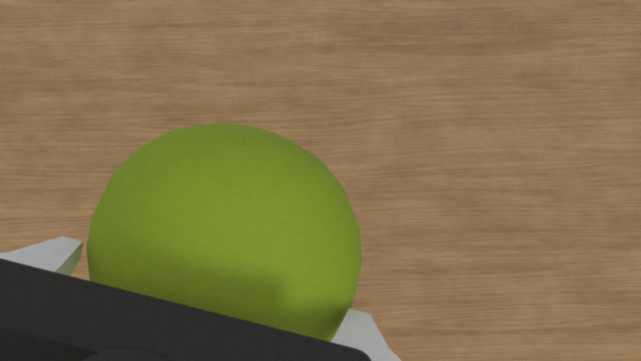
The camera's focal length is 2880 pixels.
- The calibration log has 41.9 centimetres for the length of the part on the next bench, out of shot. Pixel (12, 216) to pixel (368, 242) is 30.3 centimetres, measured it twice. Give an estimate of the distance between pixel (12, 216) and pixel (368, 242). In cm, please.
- 30.3 centimetres
